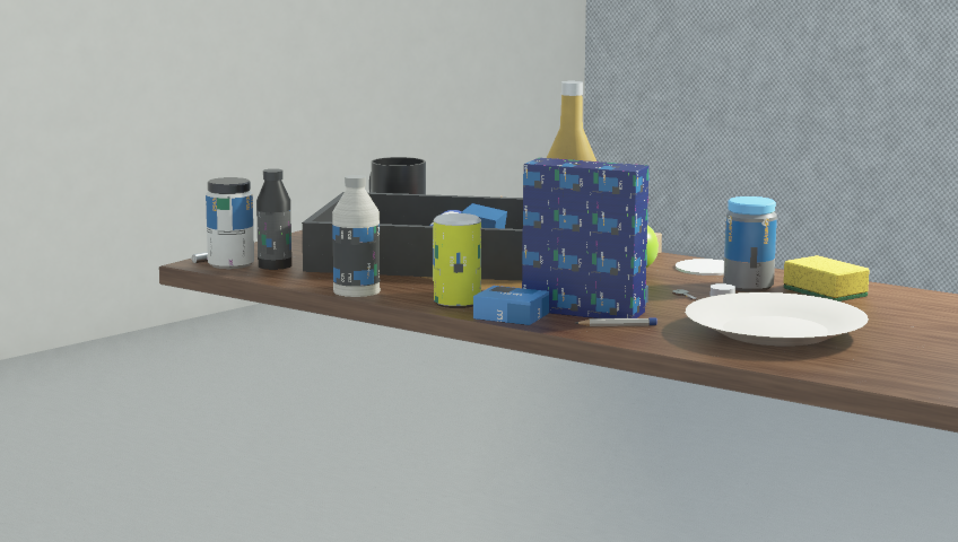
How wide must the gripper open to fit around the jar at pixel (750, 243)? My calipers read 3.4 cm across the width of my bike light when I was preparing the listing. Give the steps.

Distance from the camera ≈ 249.7 cm
Endpoints: (724, 242), (775, 244)
Size in the image = √((775 − 724)² + (244 − 242)²) = 51 px
Focal length ≈ 1750 px
Actual size = distance from the camera × size in the image / focal length = 249.7 × 51 / 1750 = 7.3 cm
